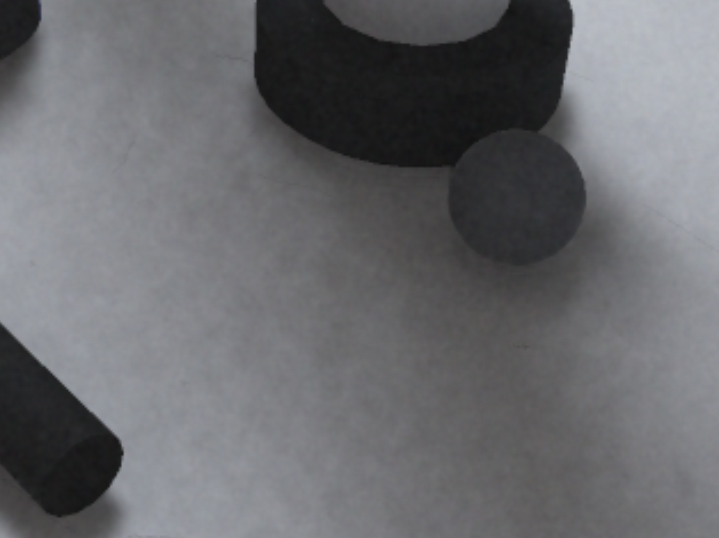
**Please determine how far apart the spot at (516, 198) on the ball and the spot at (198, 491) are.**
0.123 metres

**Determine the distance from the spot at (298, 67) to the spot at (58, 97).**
0.088 metres

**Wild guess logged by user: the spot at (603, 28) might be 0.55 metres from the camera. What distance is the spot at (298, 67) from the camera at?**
0.481 metres

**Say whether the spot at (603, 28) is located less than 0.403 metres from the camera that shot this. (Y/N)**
N

